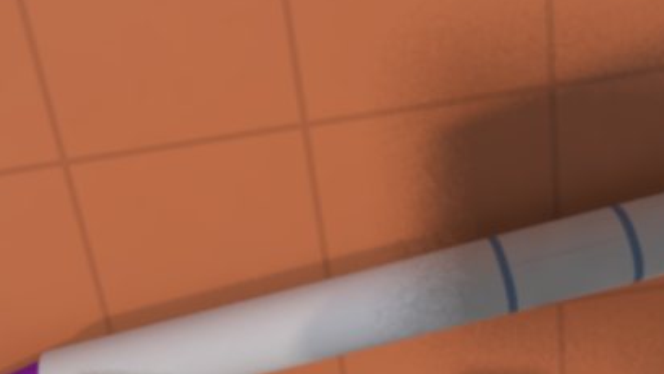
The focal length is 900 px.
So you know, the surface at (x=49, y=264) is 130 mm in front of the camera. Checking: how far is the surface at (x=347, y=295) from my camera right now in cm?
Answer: about 12.6 cm
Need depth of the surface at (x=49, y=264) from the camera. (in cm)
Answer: 13 cm
